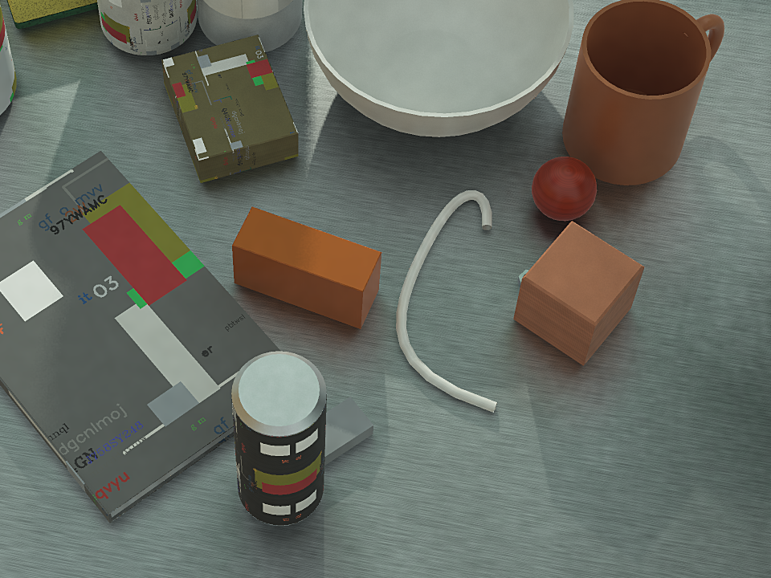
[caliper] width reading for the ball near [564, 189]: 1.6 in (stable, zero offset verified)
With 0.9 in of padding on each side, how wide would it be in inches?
3.4 in
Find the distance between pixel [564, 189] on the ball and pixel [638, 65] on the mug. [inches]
4.7 in
